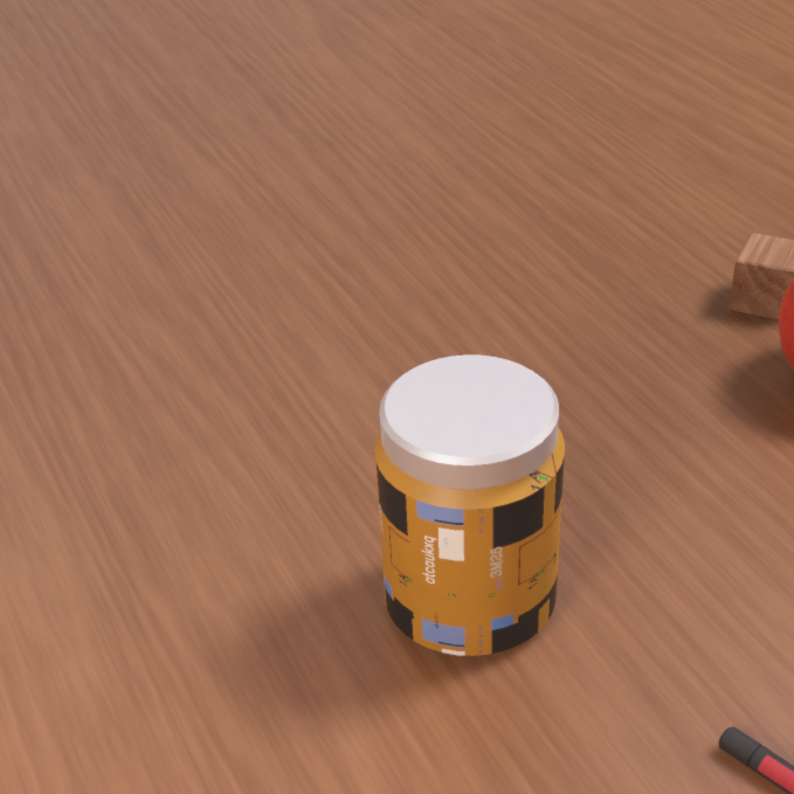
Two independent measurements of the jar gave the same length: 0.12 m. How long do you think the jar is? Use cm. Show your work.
True size = 12.0 cm, as given
Answer: 12.0 cm
